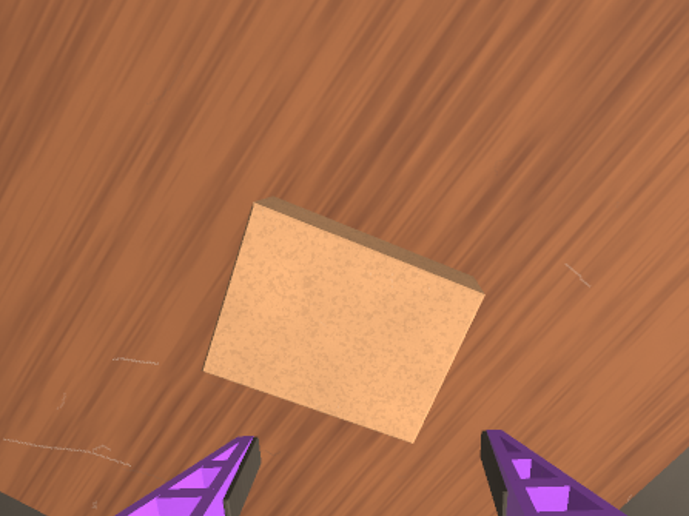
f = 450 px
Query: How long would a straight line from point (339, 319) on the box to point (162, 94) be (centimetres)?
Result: 10 cm
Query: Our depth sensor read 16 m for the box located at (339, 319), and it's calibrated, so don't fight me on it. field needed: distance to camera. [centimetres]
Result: About 15.5 cm, going by the photo. Is 16 m a typo?
